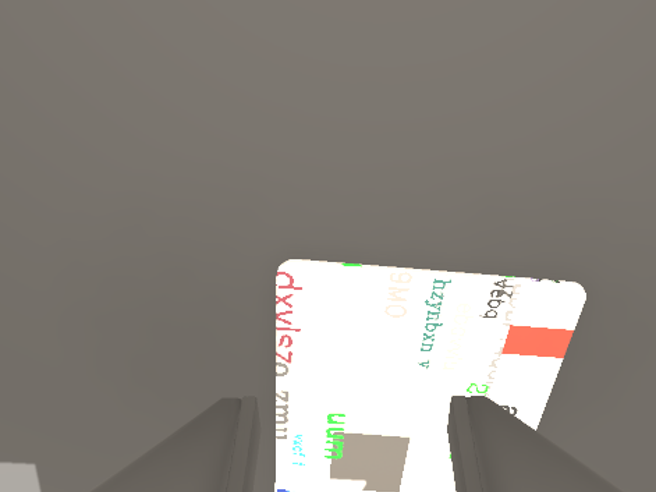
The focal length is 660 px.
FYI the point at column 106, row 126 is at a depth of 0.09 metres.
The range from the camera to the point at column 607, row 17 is 0.08 metres.
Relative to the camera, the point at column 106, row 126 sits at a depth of 0.09 metres.
